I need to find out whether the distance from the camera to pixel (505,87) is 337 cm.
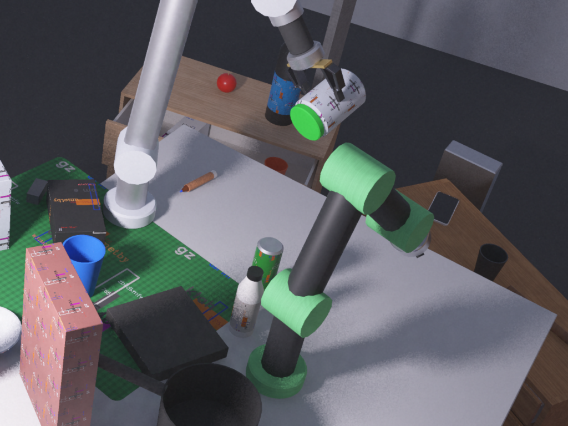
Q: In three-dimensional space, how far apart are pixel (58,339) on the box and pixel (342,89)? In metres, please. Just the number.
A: 0.78
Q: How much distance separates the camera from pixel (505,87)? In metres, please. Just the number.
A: 4.78
